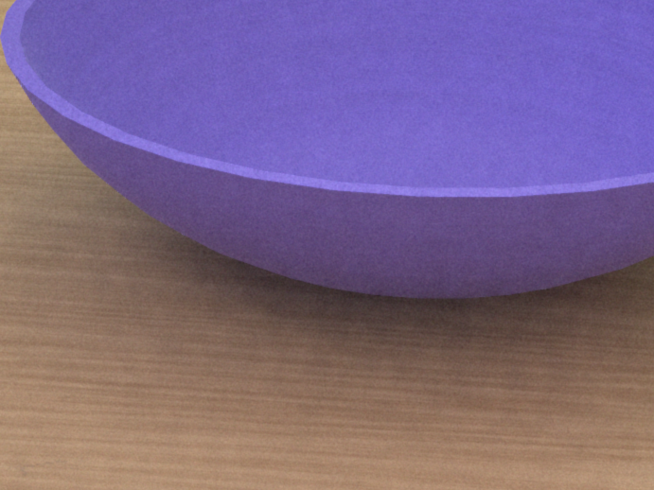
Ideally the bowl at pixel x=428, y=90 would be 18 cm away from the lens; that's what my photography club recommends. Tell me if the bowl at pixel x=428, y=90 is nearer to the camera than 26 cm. No.
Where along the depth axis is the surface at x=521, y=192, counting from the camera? Somewhere near 33.3 cm.
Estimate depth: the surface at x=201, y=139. 41.8 cm.
